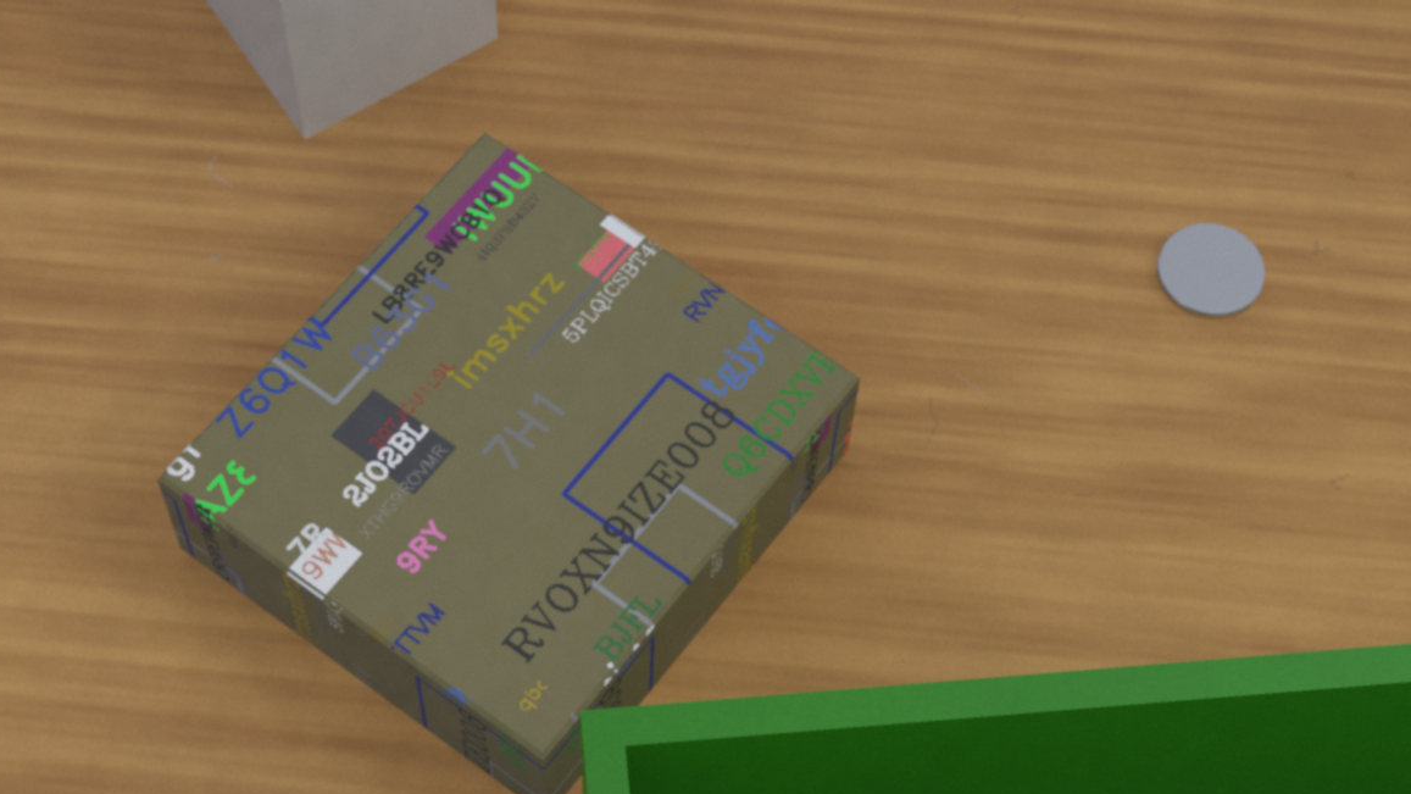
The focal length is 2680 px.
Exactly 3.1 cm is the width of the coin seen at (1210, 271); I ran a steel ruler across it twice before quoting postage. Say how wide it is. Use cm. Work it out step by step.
Physical span = 3.1 cm (given)
Answer: 3.1 cm
